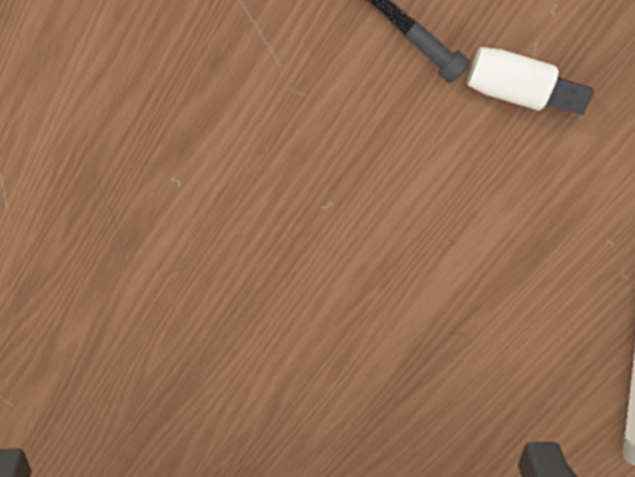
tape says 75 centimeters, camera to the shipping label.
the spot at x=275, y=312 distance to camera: 25.6 centimeters.
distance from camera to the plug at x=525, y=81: 20.1 centimeters.
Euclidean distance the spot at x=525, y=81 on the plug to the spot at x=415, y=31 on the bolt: 3.6 centimeters.
